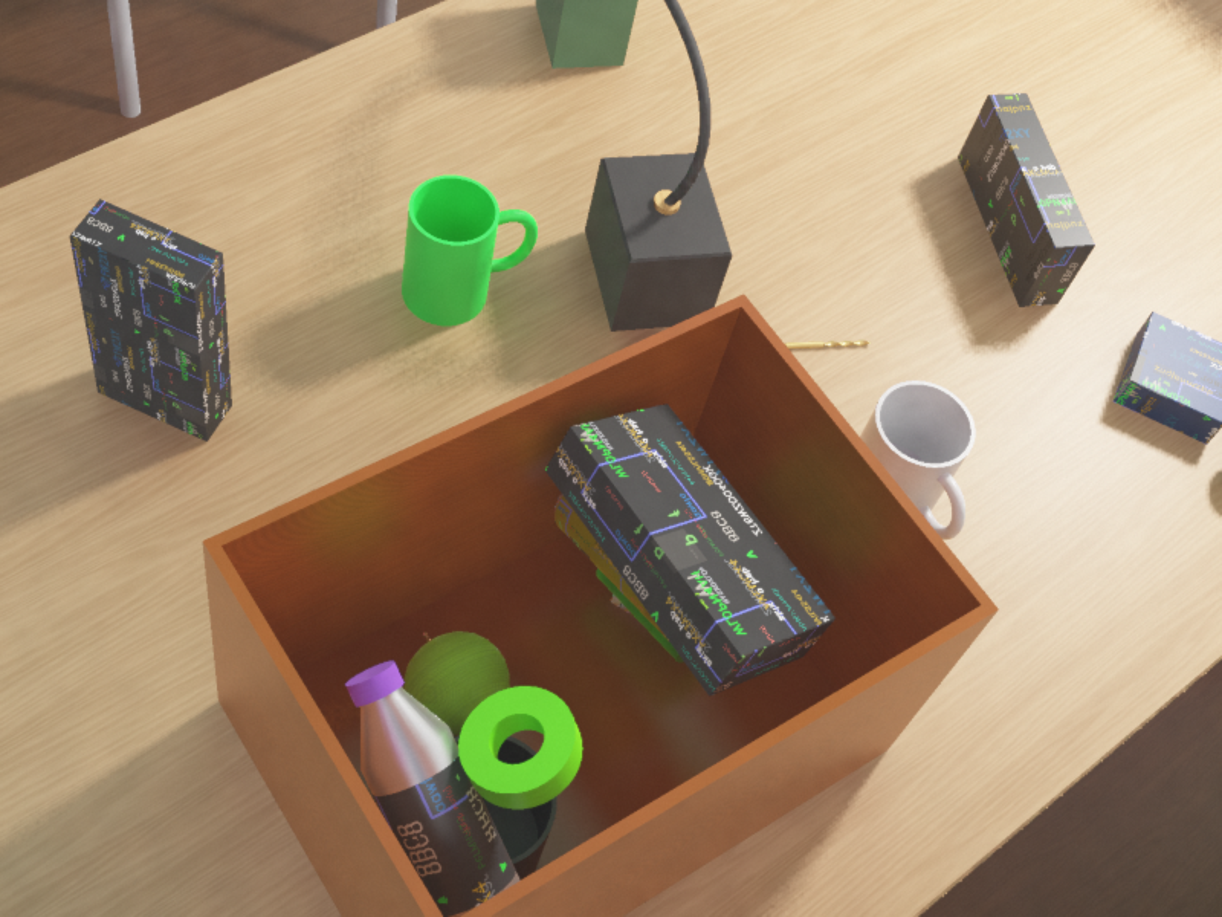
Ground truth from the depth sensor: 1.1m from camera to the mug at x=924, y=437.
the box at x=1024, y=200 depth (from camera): 1.2m
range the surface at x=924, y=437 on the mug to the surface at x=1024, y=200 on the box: 0.2m
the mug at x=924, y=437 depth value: 1.1m
